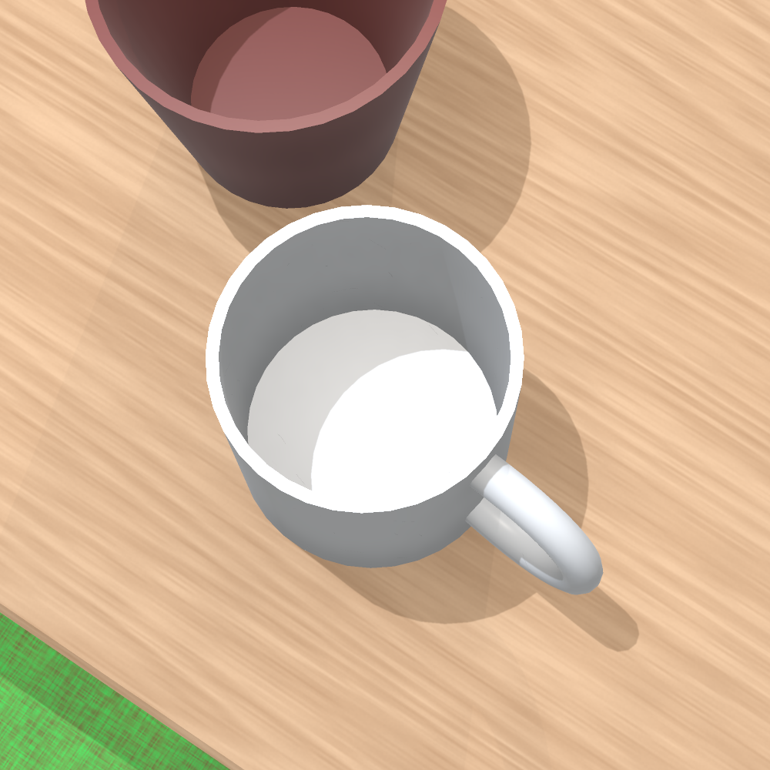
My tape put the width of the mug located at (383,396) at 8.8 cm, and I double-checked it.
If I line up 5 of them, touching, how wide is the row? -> 44 cm.
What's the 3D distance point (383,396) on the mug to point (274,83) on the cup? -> 11.9 cm.
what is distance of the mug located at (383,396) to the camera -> 65.8 cm.
